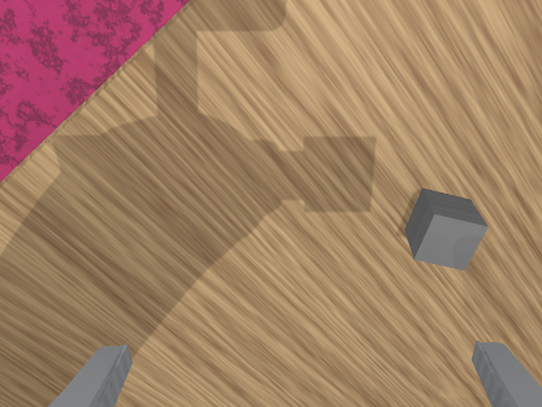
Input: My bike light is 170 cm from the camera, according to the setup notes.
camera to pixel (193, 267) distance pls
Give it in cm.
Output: 23.7
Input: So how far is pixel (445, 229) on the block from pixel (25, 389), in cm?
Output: 28.6
